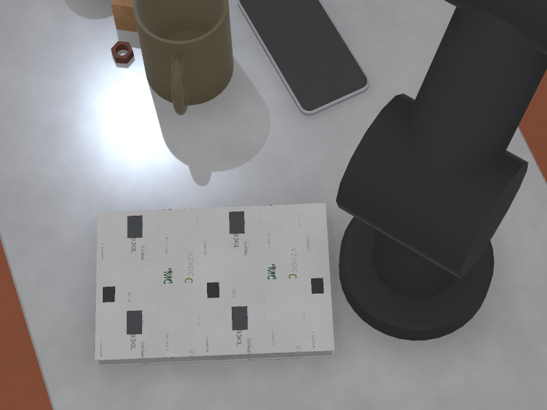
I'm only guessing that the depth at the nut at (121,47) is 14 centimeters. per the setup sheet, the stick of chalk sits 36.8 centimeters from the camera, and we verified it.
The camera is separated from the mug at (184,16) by 133 centimeters.
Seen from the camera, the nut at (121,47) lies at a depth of 134.3 centimeters.
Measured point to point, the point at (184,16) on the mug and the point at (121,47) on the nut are 7 centimeters apart.
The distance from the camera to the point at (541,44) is 95.8 centimeters.
